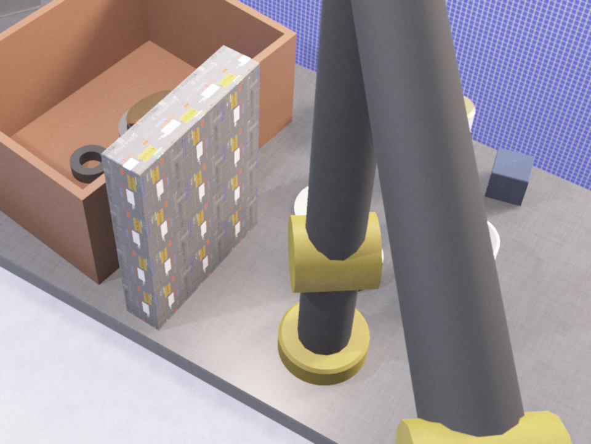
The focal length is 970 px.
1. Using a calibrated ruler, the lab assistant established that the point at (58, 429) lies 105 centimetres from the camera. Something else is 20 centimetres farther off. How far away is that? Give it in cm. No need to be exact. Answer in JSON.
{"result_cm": 125}
